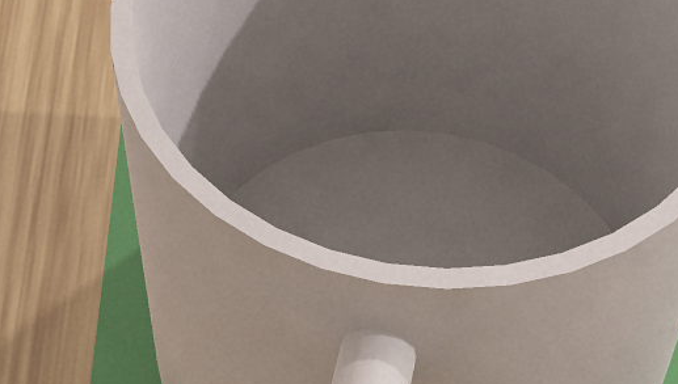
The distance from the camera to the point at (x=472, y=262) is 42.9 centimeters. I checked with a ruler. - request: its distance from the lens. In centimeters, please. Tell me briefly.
I'll go with the given 42.9 centimeters.
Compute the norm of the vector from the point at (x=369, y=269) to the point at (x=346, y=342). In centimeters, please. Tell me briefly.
I get 1.9 centimeters.
